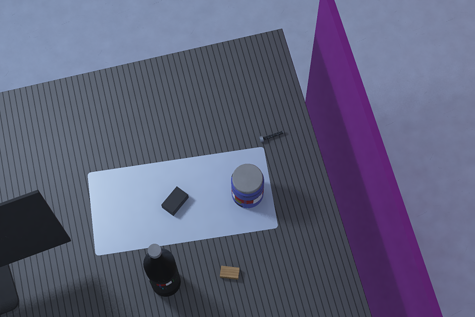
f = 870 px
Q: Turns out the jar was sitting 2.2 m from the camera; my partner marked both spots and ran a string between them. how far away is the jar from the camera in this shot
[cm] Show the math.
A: Distance = 220.0 cm (as stated)
No estimate is needed, so the answer is 220.0 cm.
